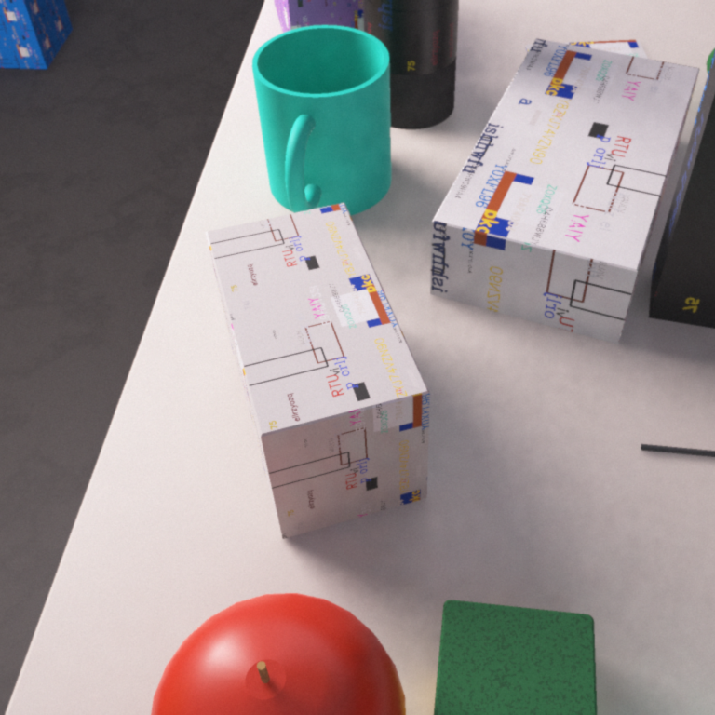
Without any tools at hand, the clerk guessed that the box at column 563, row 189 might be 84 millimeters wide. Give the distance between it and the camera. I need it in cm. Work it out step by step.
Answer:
Real span ≈ 10.4 cm
Edge pixels: (471, 153), (658, 209)
Apparent span = √((658 − 471)² + (209 − 153)²) = 195 px
Focal length ≈ 870 px
Depth = focal length × real span / apparent span = 870 × 10.4 / 195 = 46.4 cm
